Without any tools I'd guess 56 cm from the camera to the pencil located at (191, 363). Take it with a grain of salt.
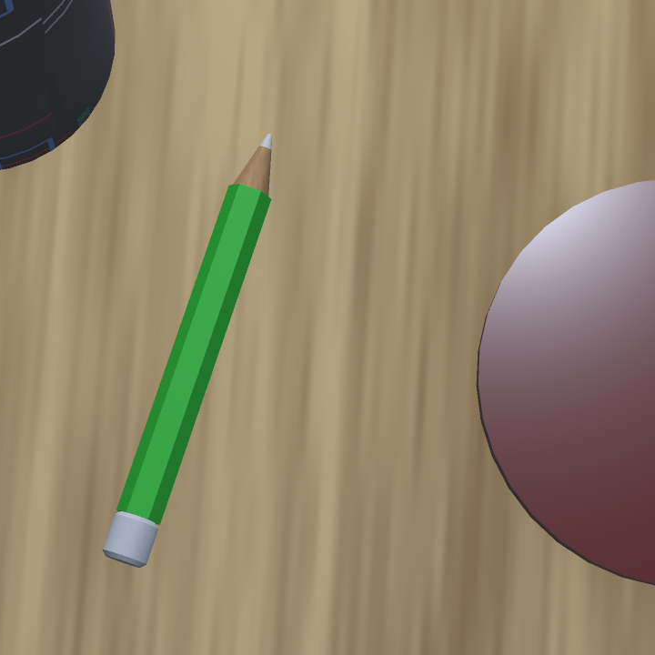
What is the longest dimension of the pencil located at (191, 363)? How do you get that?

Distance from the camera ≈ 45.4 cm
Edge pixels: (122, 561), (270, 134)
Size in the image = √((270 - 122)² + (561 - 134)²) = 452 px
Focal length ≈ 2090 px
Actual size = distance from the camera · size in the image / focal length = 45.4 · 452 / 2090 = 9.8 cm
